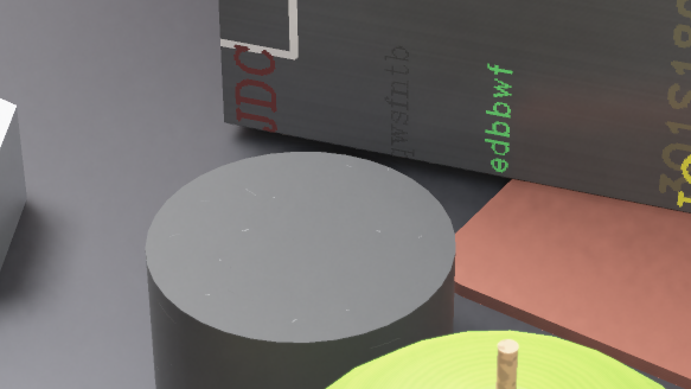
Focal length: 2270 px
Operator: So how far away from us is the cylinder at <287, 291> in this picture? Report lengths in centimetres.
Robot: 34.4 cm.
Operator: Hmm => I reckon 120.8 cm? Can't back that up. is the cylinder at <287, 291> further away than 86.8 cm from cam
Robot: Nope.
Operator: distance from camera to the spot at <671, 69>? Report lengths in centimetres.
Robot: 38.3 cm.
